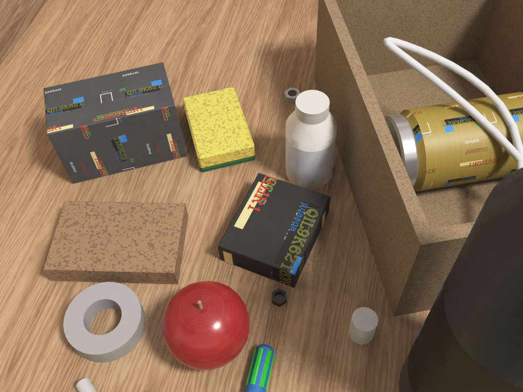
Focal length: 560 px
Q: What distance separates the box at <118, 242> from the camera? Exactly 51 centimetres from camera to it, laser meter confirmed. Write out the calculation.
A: Distance ≈ 51.0 cm (given)
There's nothing to calculate: the depth is 51.0 cm.
